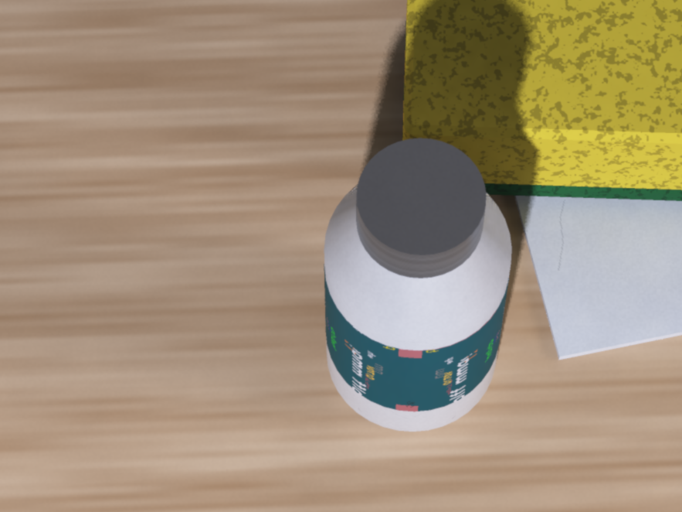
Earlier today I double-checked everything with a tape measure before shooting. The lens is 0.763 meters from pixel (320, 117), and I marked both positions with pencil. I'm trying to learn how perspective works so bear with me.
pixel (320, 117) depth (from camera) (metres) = 0.763
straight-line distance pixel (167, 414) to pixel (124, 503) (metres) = 0.03
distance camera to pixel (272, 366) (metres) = 0.728
